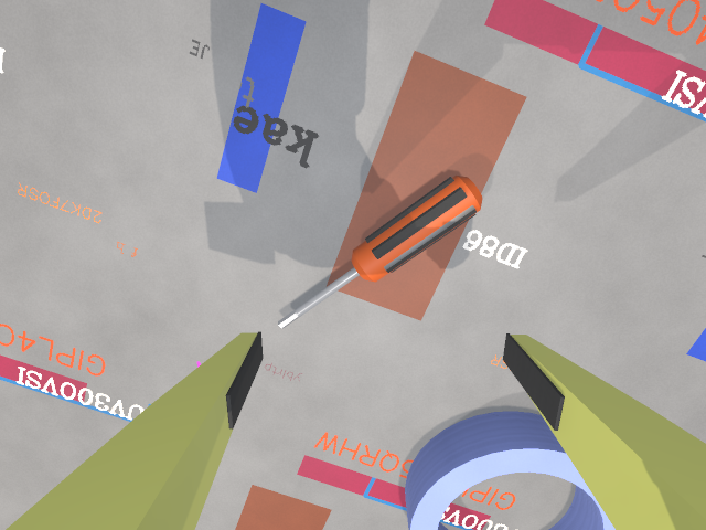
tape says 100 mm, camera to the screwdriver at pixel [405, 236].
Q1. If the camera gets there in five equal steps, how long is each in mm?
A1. 20

